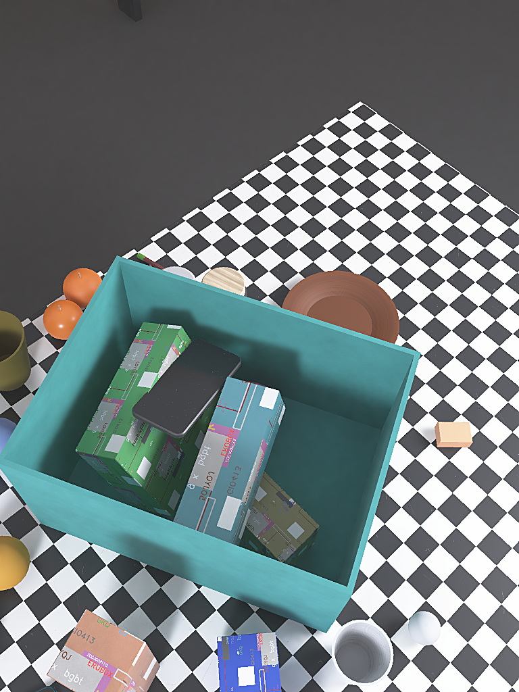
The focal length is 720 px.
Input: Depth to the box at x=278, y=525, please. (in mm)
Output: ~891 millimeters.
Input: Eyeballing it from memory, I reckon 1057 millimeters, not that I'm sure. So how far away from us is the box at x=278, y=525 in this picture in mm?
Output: ~891 millimeters.
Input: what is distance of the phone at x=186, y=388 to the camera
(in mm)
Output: ~892 millimeters.
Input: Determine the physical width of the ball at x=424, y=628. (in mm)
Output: ~38 millimeters.
